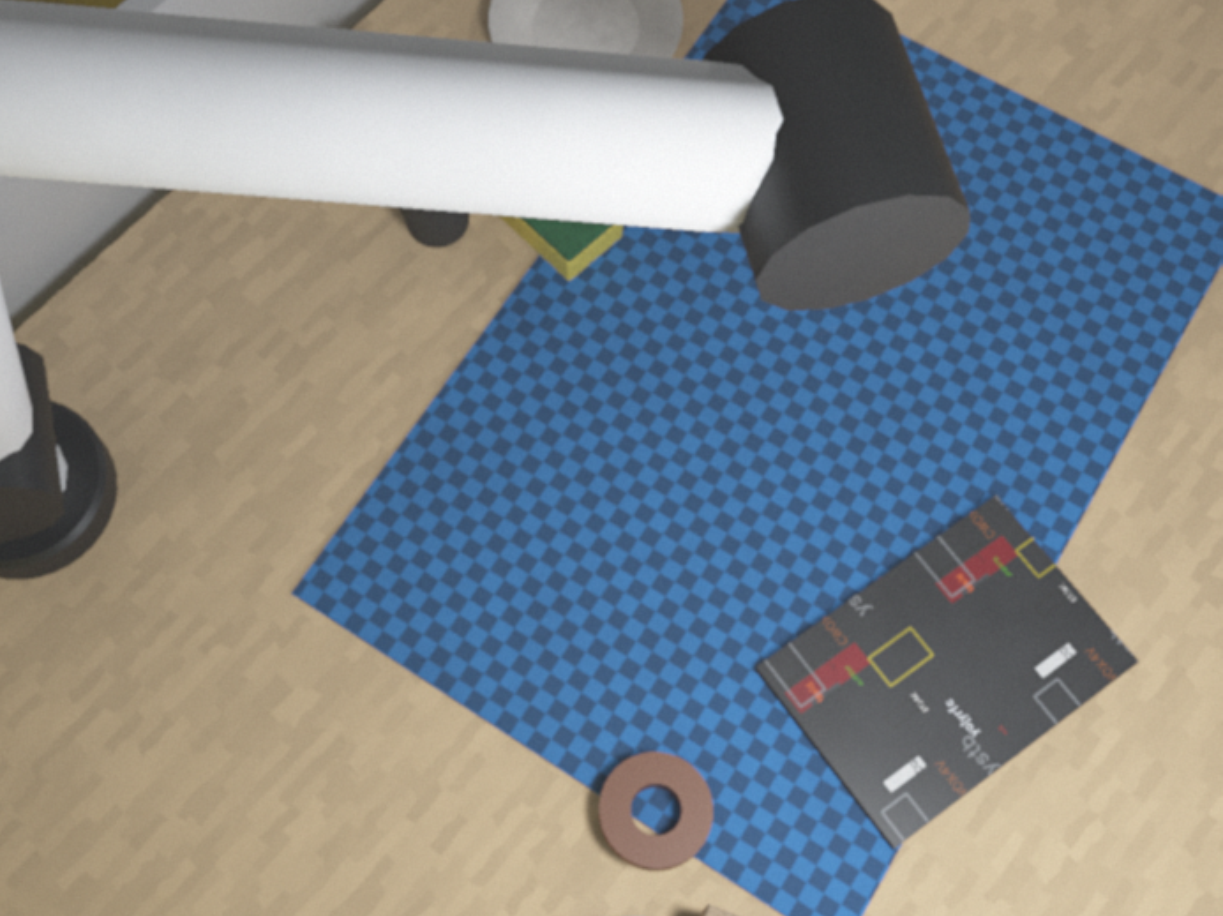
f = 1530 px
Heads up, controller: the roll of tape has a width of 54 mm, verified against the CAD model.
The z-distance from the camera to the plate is 920 mm.
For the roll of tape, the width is 54 mm.
